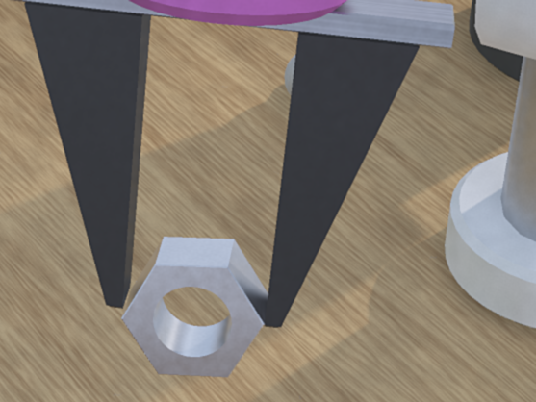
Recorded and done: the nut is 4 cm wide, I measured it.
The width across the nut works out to 4 cm.
